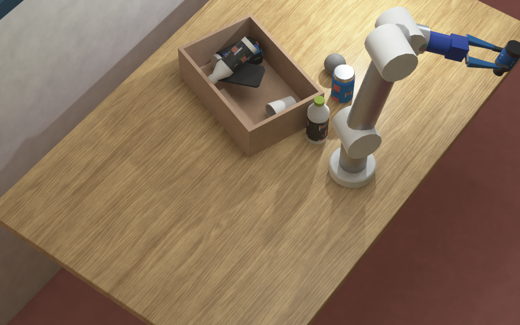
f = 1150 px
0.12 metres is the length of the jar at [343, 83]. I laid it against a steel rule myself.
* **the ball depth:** 3.58 metres
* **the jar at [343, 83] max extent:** 0.12 metres
